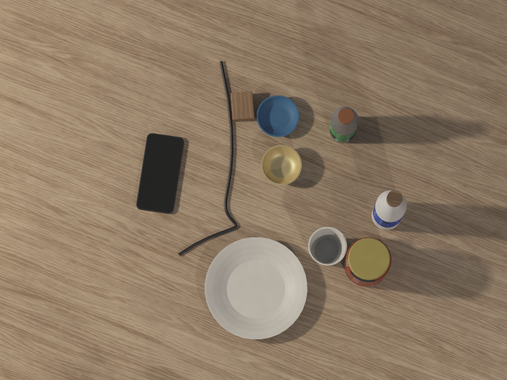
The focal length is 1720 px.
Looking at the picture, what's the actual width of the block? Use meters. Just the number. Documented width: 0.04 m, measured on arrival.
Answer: 0.04
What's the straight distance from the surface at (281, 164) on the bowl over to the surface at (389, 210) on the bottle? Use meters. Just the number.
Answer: 0.27
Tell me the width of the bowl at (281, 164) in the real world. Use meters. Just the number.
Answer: 0.07
